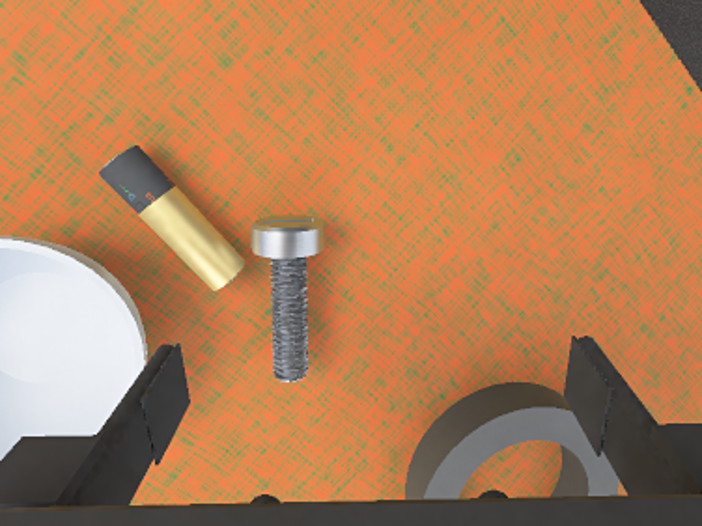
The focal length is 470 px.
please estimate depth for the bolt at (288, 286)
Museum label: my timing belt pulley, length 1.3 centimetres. 20.1 centimetres
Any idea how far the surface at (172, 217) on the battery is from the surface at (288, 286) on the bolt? 5.4 centimetres
